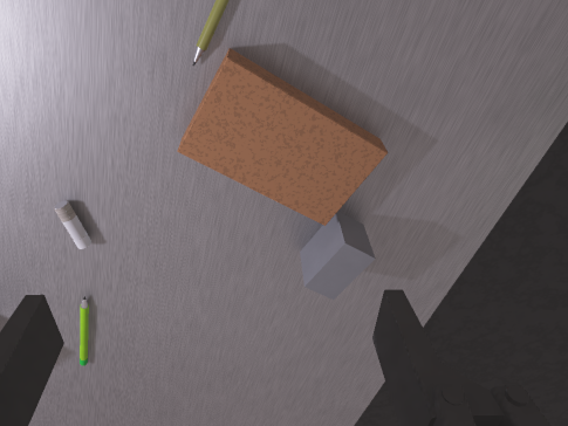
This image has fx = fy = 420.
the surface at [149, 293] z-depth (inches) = 18
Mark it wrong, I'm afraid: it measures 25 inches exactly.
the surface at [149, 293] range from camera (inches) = 25
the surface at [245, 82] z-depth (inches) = 17
